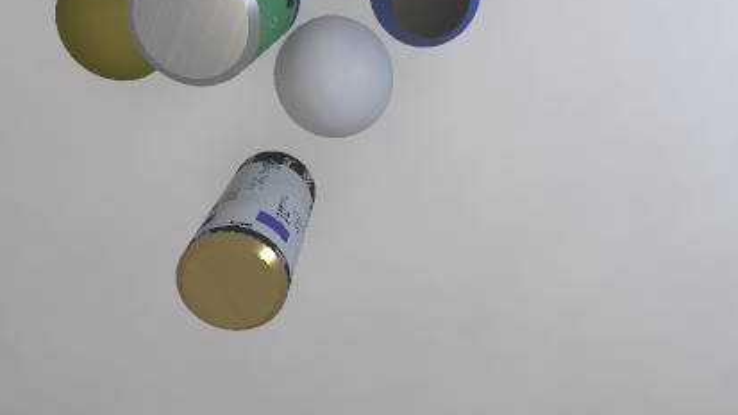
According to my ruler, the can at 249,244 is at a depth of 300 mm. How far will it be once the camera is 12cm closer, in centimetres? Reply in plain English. That would be 18cm.
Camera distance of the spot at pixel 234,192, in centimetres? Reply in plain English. The camera is 35.3cm from the spot at pixel 234,192.
